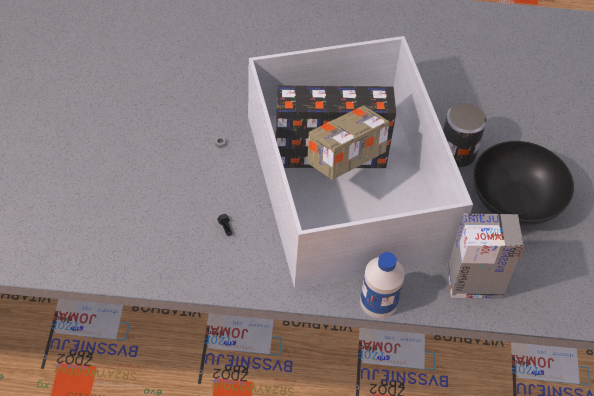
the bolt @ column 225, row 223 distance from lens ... 1.87 m
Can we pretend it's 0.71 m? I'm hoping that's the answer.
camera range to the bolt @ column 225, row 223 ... 1.87 m
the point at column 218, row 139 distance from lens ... 1.99 m
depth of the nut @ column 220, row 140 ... 2 m
